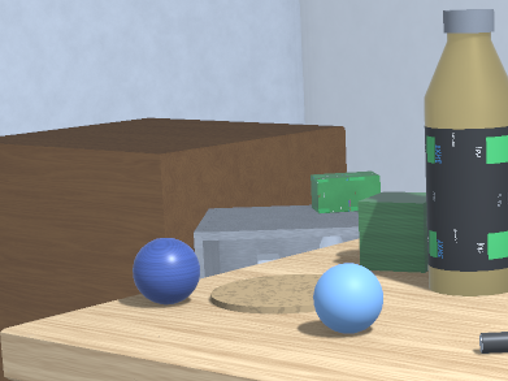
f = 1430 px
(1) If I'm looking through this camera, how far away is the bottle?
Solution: Roughly 837 mm.
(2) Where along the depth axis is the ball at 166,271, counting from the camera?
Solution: I'd estimate 835 mm.
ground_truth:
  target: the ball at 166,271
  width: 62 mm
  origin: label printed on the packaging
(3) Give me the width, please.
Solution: 62 mm wide.
